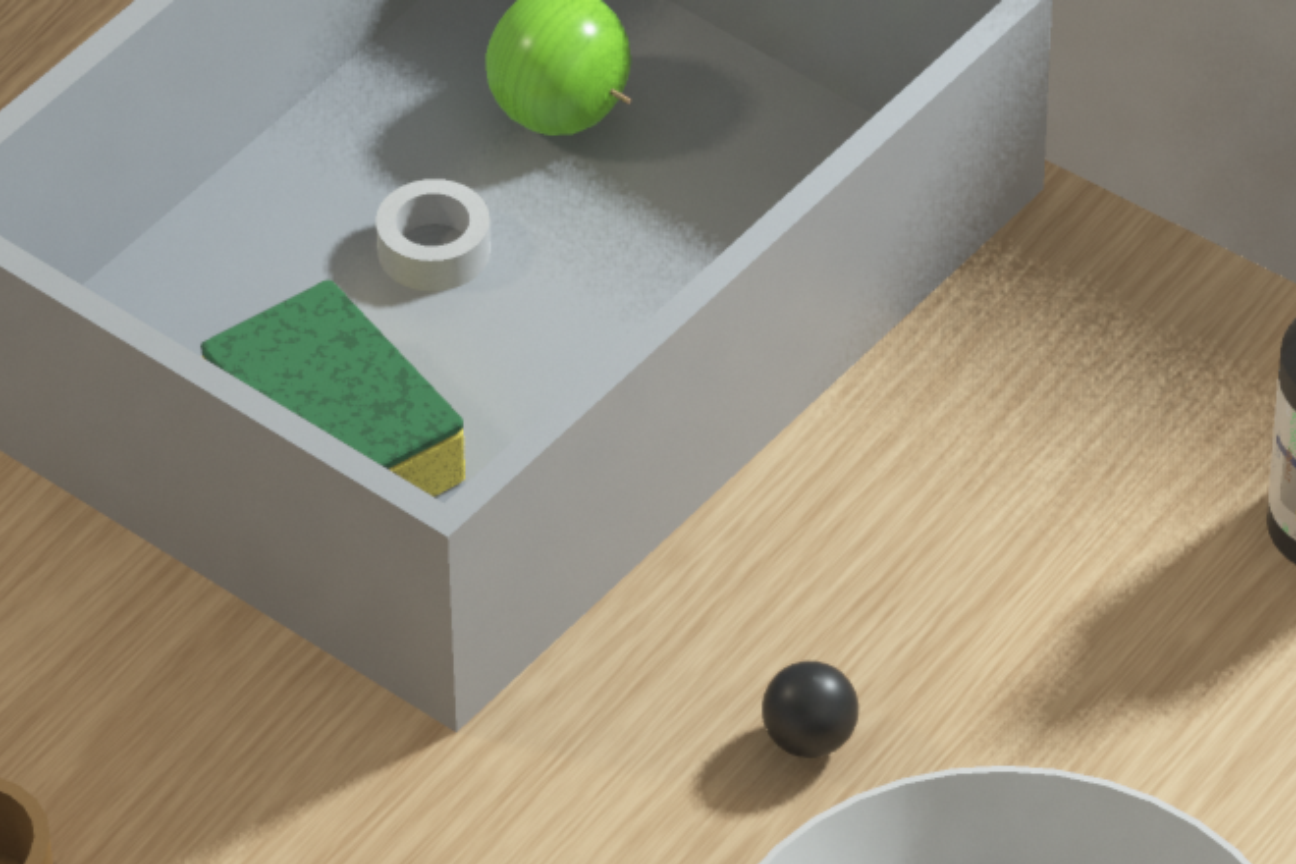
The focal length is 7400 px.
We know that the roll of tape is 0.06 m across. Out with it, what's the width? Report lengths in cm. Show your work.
True span ≈ 6.0 cm (your figure)
Answer: 6.0 cm
